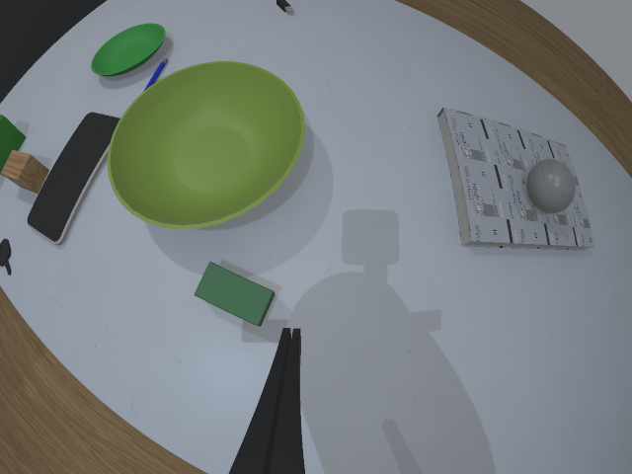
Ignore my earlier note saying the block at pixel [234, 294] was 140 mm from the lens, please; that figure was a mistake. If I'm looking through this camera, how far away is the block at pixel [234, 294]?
190 mm
